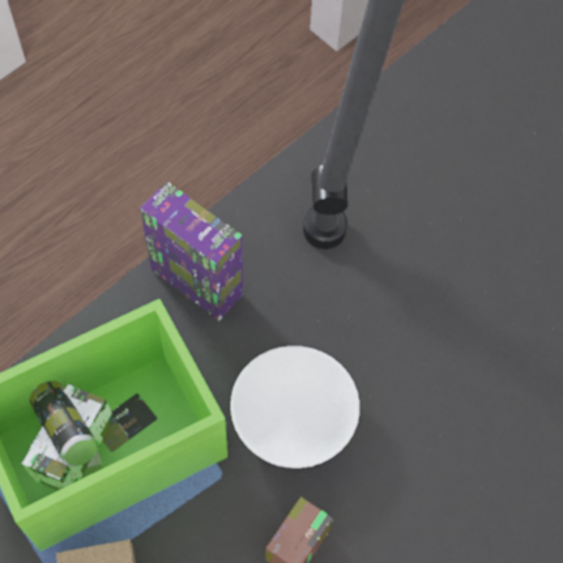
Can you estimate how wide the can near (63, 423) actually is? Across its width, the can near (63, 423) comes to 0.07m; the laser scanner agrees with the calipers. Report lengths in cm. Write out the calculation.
Actual size ≈ 7.0 cm (given)
So the width is 7.0 cm.
